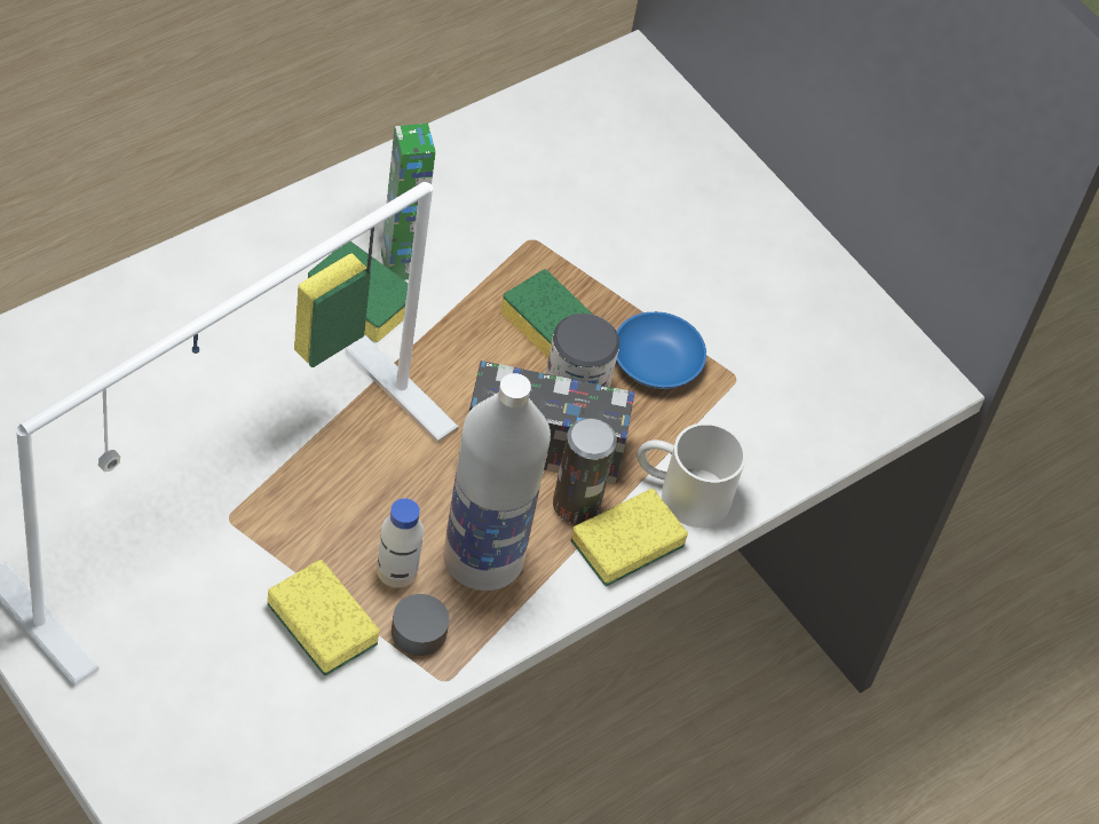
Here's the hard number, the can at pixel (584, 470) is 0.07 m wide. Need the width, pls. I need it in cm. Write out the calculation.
True span ≈ 7.0 cm (as stated)
No estimate is needed, so the answer is 7.0 cm.
